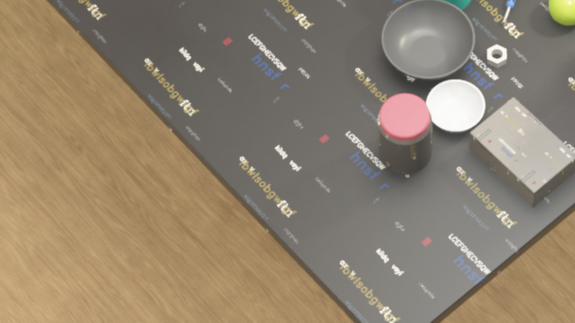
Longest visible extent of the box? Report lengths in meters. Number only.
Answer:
0.16
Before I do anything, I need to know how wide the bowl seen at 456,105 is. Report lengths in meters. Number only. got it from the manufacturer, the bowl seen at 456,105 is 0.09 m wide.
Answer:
0.09
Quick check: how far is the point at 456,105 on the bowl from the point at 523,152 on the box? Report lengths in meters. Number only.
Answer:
0.17
